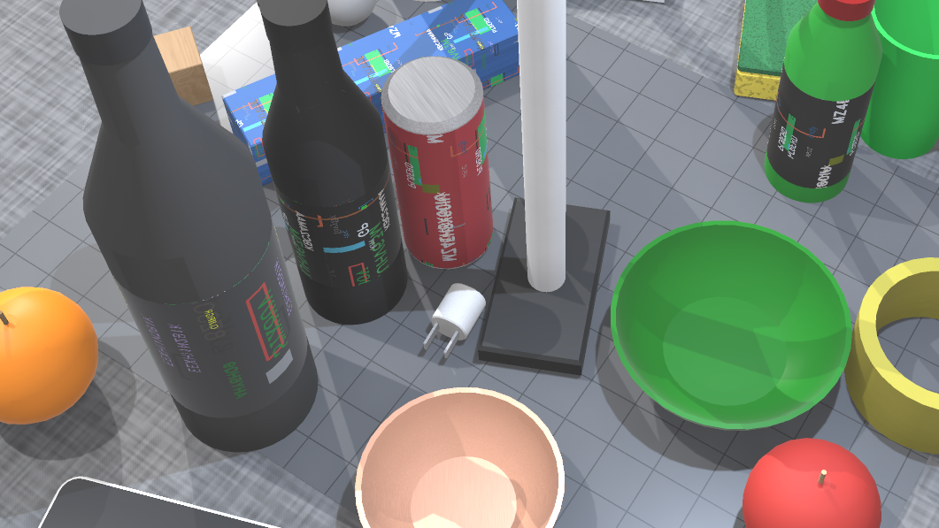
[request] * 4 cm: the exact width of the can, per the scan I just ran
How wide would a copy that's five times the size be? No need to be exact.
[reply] 20 cm.
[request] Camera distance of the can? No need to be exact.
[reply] Around 55 cm.
